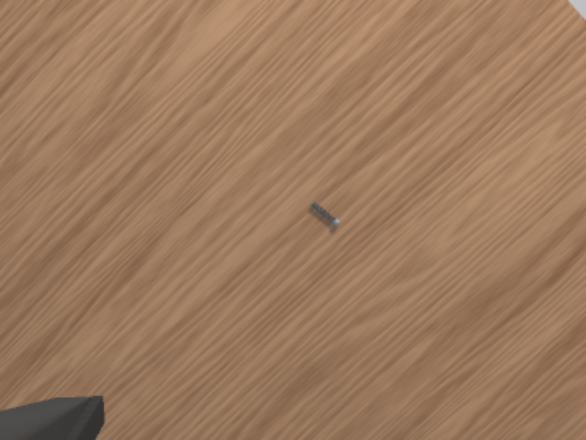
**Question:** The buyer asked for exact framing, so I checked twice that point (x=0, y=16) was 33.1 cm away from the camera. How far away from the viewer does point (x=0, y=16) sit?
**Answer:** 33.1 cm

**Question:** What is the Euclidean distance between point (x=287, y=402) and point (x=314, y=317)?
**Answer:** 4.2 cm

